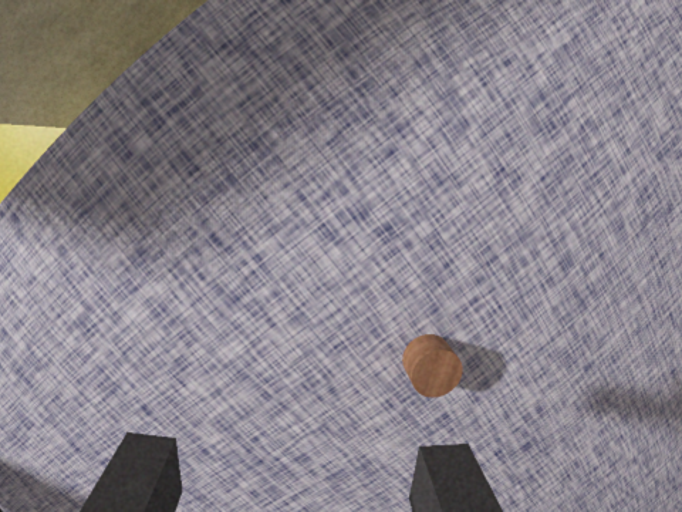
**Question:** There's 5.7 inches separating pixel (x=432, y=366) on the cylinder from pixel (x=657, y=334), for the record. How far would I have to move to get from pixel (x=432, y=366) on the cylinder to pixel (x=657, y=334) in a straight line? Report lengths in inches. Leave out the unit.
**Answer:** 5.7

